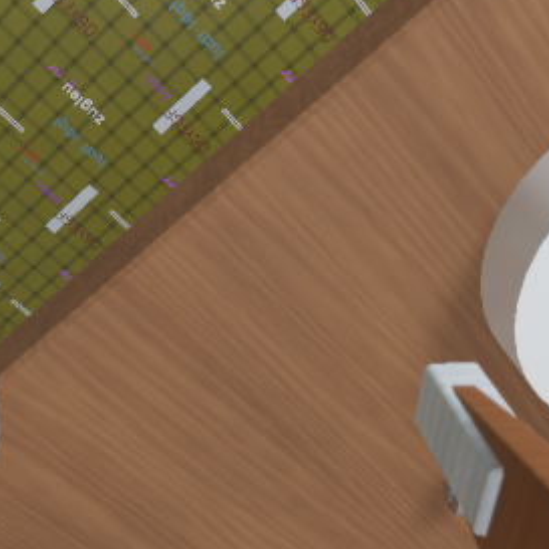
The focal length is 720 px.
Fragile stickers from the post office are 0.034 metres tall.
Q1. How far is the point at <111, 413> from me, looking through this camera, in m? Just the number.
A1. 0.242

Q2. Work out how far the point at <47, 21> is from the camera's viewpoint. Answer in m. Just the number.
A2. 0.927

